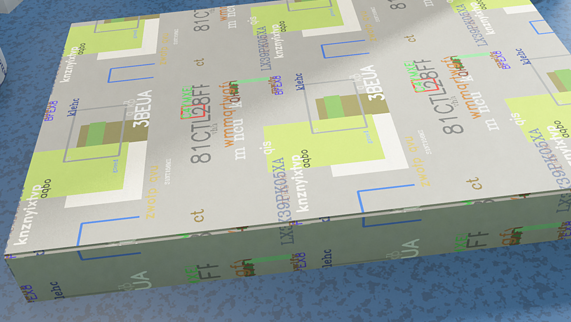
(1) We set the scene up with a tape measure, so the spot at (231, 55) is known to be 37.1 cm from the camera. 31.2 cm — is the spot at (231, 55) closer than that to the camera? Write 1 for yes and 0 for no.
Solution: 0
